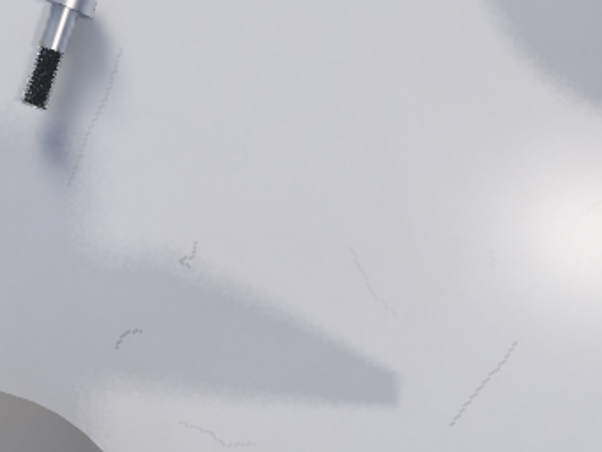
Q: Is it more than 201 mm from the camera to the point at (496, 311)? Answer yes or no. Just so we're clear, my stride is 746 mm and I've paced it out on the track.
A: No.
